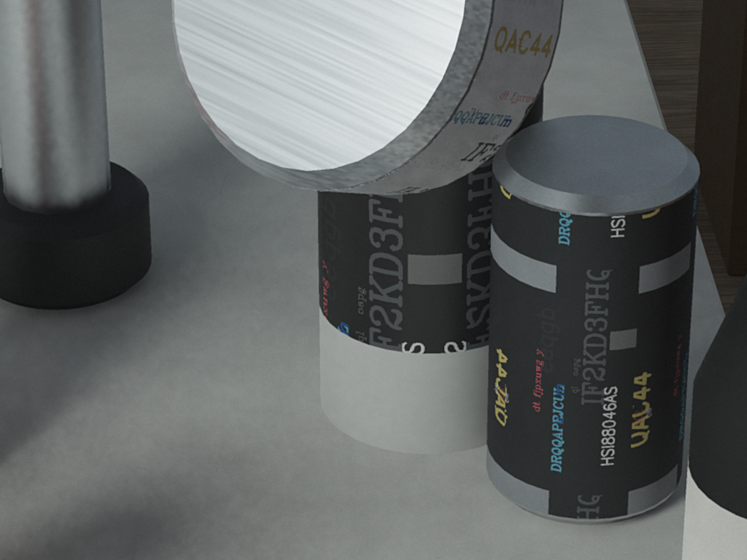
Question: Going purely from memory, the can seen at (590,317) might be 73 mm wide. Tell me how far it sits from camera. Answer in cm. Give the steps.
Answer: Actual span: about 6.5 cm
Edge pixels: (489, 317), (690, 322)
Apparent span = sqrt((690 - 489)^2 + (322 - 317)^2) = 201 px
Focal length: about 2750 px
Depth = focal length * actual span / apparent span = 2750 * 6.5 / 201 = 88.9 cm
